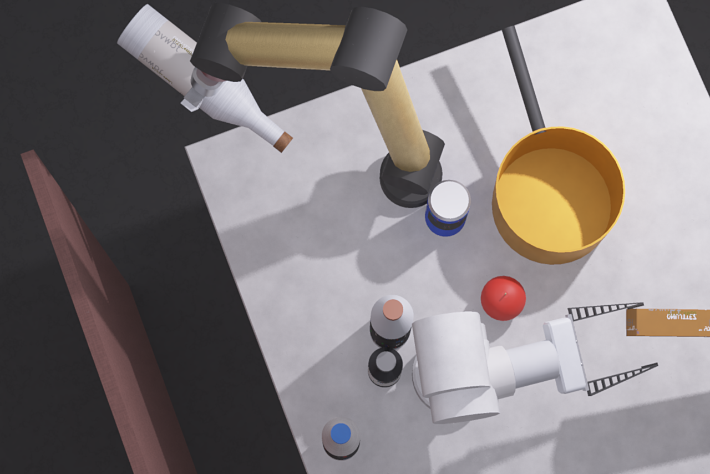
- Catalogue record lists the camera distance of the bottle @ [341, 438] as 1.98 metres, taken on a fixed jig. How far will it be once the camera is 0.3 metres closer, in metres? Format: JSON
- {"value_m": 1.68}
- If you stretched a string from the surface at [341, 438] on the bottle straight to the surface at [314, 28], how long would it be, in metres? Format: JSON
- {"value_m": 0.51}
